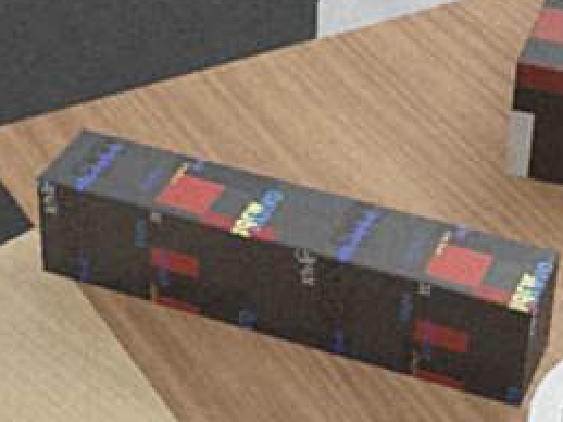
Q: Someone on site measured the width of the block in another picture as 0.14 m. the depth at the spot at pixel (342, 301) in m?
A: 0.659 m
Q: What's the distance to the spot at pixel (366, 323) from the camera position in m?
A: 0.66 m
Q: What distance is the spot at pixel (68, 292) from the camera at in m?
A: 0.704 m
